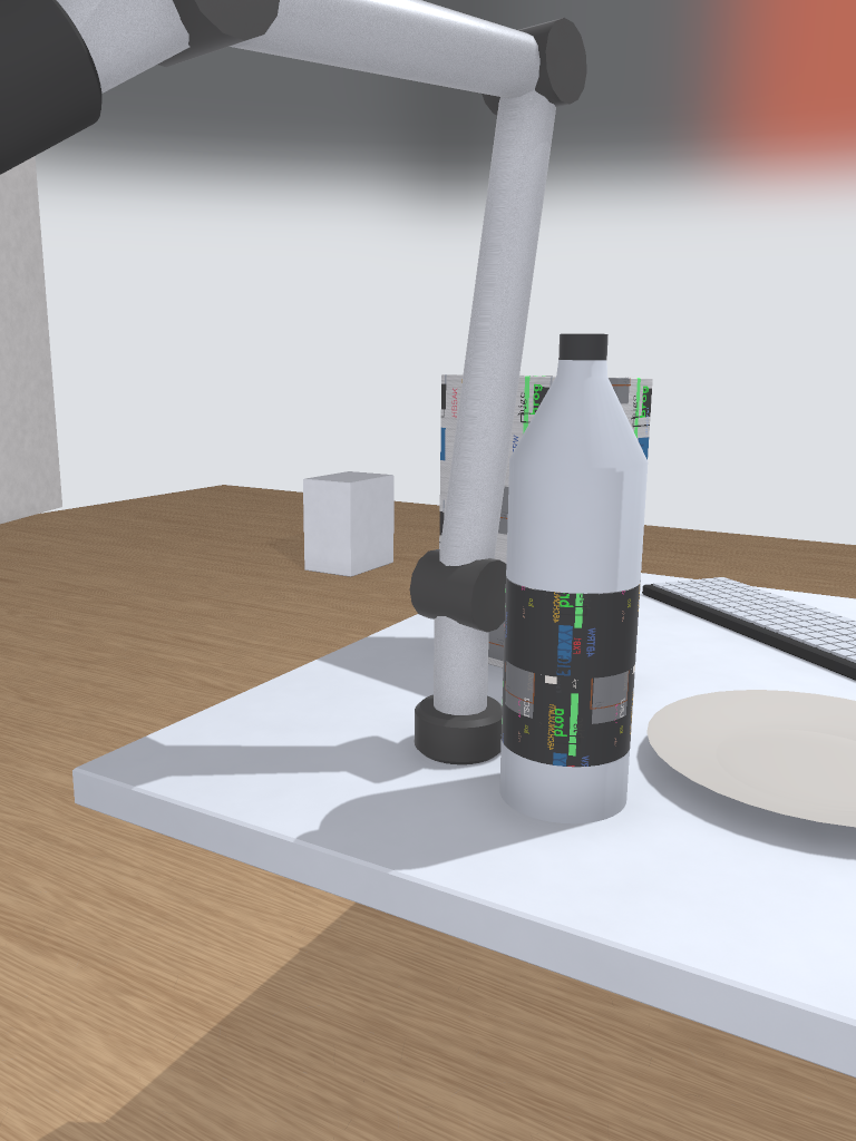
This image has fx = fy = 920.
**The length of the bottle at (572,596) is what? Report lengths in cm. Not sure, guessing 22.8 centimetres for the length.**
31.2 centimetres

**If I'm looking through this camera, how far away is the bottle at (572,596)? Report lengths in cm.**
56.5 centimetres

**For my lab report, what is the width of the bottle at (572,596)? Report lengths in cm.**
8.5 centimetres

